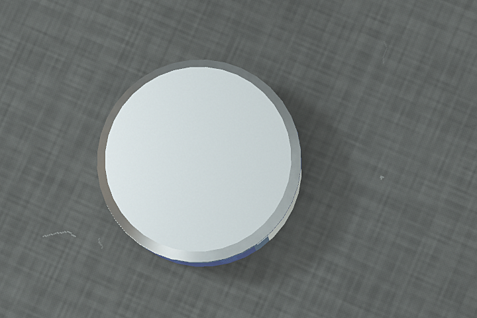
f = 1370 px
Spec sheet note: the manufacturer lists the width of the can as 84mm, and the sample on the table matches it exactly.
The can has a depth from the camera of 564mm.
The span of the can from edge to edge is 84mm.
